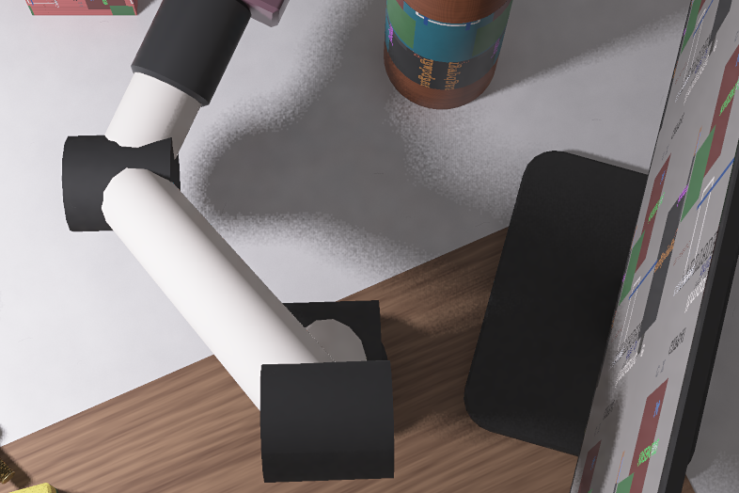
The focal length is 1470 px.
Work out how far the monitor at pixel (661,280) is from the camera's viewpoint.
79.5 cm
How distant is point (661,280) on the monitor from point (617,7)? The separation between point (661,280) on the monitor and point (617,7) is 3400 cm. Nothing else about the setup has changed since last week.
That 3400 cm doesn't fit this picture. I'd estimate 41.2 cm.
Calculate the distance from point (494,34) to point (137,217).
28.2 cm
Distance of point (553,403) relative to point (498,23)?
27.2 cm
